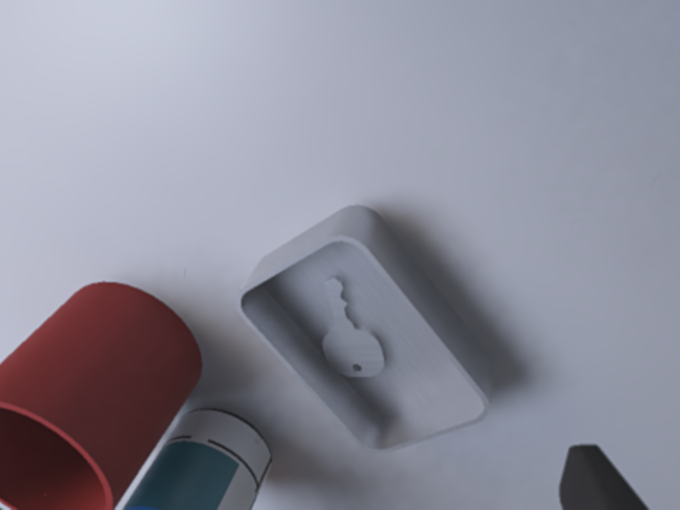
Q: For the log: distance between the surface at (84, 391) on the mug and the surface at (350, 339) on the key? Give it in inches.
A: 4.2 inches
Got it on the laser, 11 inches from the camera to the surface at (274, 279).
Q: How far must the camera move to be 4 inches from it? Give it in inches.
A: 7 inches
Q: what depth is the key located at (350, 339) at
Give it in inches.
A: 11.1 inches
